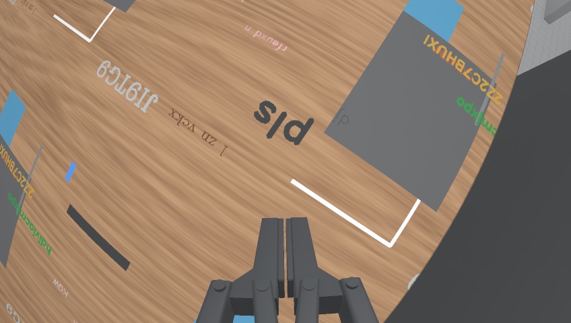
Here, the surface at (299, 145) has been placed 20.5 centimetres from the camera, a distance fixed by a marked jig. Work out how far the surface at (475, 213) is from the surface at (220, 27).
~90 centimetres
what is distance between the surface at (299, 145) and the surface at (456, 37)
~17.2 centimetres
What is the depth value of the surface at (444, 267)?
~75.7 centimetres
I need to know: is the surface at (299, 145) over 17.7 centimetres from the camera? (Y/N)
Y
